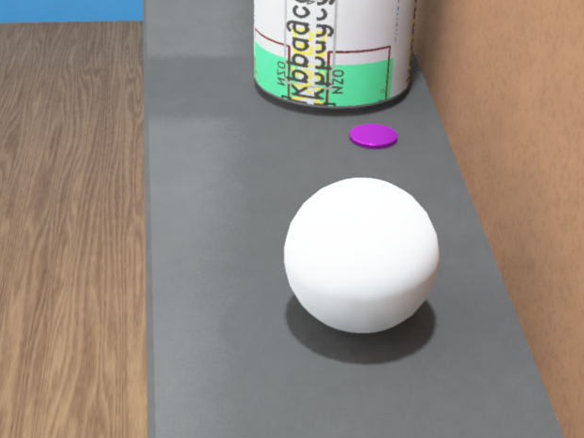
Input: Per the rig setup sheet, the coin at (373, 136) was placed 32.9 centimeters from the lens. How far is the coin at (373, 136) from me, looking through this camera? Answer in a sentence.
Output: Relative to the camera, the coin at (373, 136) sits at a depth of 32.9 centimeters.
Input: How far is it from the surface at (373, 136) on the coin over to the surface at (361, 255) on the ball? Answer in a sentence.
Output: Measured in 3D, the distance from the surface at (373, 136) on the coin to the surface at (361, 255) on the ball is 13 centimeters.
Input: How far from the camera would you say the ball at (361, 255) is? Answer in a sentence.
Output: The camera sees the ball at (361, 255) at a depth of 20.6 centimeters.
